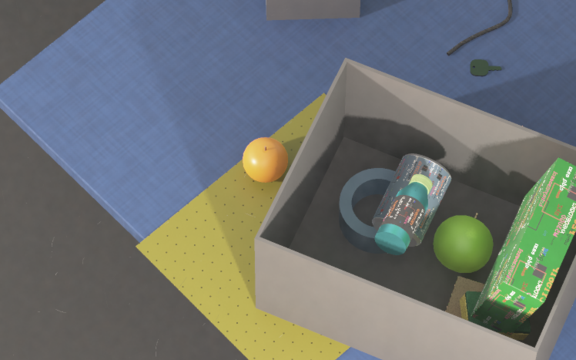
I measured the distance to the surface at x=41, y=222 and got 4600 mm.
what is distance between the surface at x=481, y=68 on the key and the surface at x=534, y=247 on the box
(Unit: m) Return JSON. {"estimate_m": 0.48}
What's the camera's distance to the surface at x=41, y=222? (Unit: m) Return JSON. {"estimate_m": 4.6}
